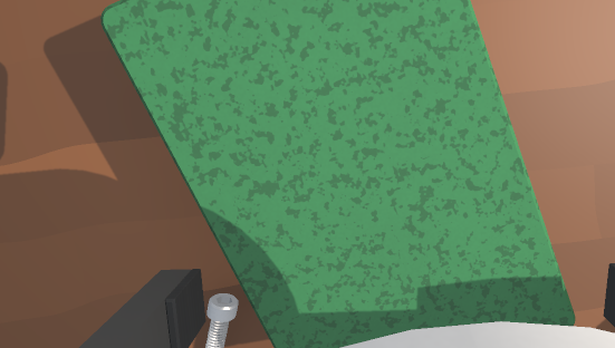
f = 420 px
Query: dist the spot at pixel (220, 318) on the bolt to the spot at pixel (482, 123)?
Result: 10 cm
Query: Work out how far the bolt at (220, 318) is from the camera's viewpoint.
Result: 14 cm
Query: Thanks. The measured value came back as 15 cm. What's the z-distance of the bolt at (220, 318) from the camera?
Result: 15 cm
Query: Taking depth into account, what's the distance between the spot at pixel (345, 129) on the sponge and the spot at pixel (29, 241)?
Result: 13 cm
